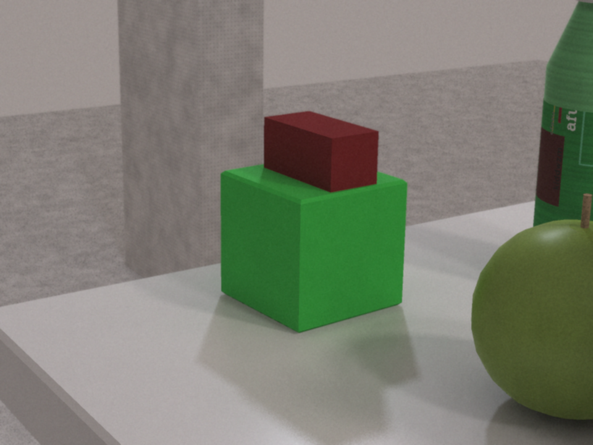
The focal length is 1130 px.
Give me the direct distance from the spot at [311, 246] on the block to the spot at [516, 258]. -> 8.9 centimeters
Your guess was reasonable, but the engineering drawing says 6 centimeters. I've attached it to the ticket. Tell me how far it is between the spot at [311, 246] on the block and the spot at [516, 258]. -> 6 centimeters
